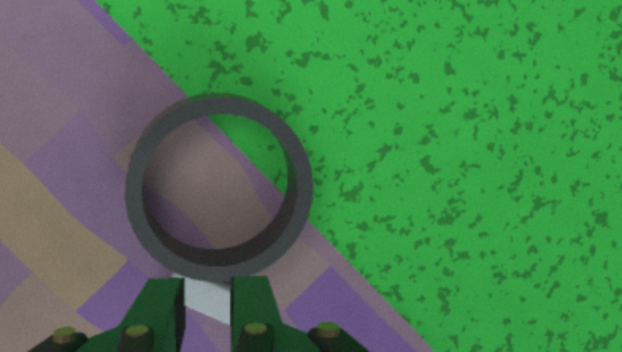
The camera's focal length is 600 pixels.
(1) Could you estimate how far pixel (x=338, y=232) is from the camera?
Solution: Approx. 34.1 centimetres
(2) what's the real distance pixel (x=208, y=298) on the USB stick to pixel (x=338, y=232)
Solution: Approx. 7.9 centimetres
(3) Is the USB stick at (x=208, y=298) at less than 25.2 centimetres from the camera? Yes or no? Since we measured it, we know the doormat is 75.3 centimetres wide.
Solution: No
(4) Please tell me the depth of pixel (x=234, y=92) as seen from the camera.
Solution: Approx. 30.9 centimetres
